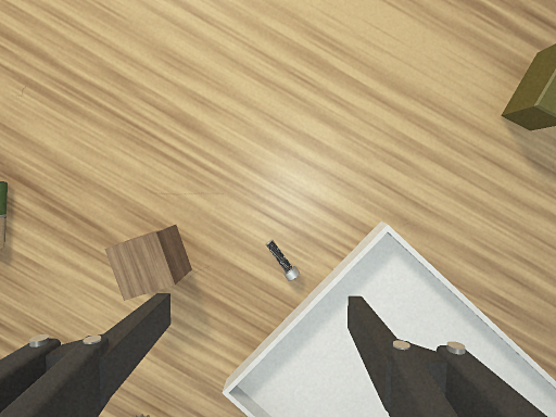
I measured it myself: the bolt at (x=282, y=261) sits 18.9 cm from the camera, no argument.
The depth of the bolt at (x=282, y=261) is 18.9 cm.
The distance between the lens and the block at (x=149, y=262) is 17 cm.
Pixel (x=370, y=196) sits 18.9 cm from the camera.
